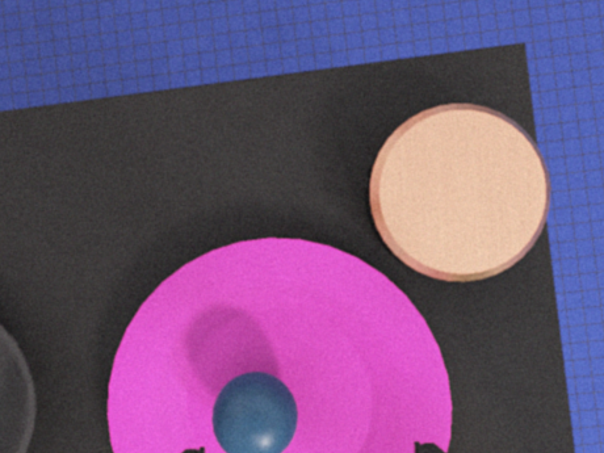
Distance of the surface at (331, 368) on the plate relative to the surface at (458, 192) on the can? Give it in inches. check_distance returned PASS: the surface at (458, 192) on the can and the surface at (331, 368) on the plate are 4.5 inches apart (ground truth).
4.5 inches.

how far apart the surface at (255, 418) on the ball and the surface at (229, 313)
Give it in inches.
2.4 inches.

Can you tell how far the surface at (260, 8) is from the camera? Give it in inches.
44.2 inches.

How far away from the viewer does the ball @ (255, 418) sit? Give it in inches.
8.9 inches.

